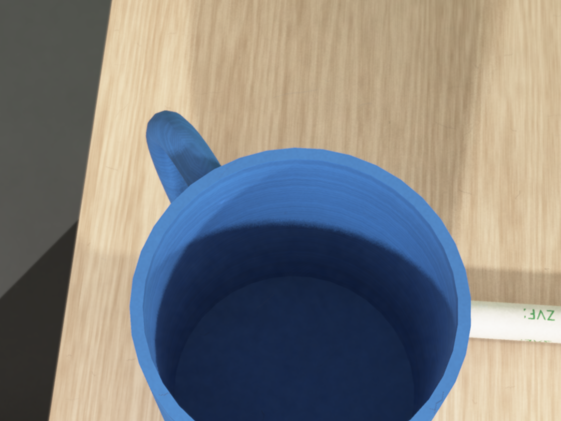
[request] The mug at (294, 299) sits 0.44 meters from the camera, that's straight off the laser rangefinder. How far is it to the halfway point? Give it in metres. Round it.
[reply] 0.22 meters.
